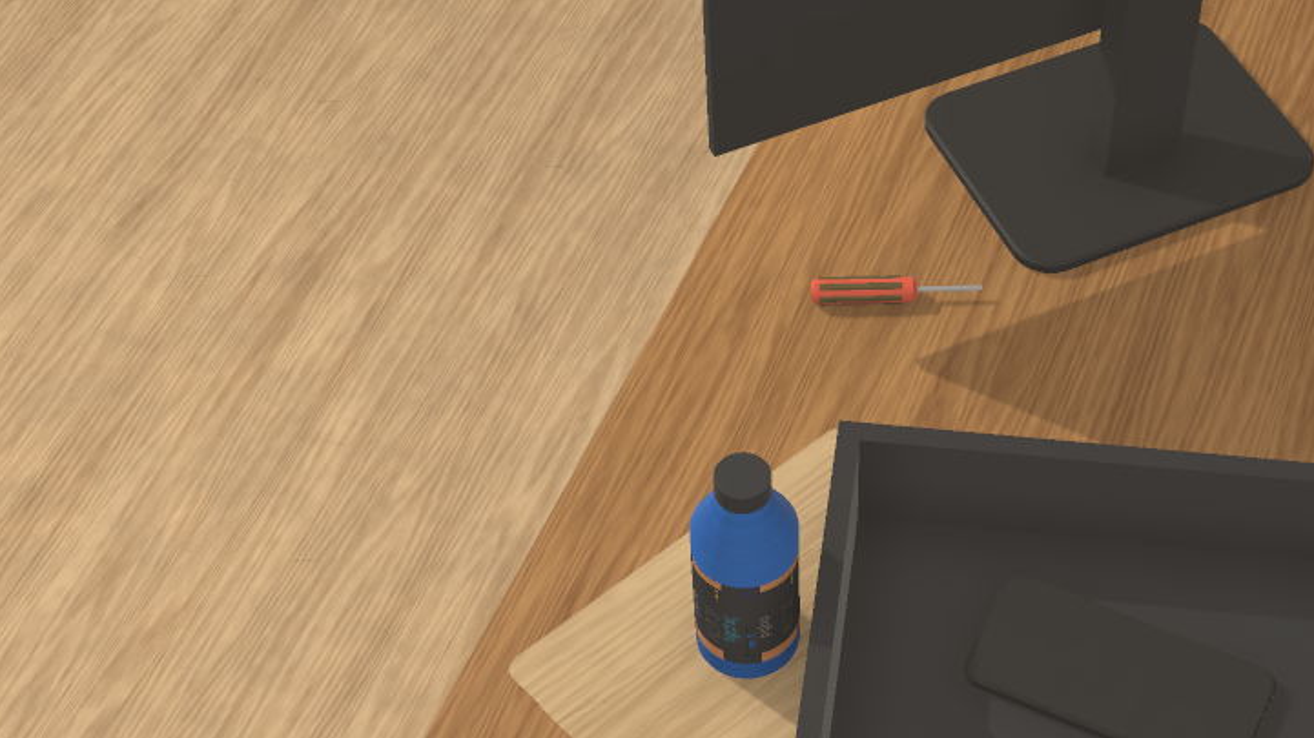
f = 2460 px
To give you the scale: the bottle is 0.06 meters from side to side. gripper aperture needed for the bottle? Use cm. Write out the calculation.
Real size ≈ 6.0 cm (your figure)
Answer: 6.0 cm
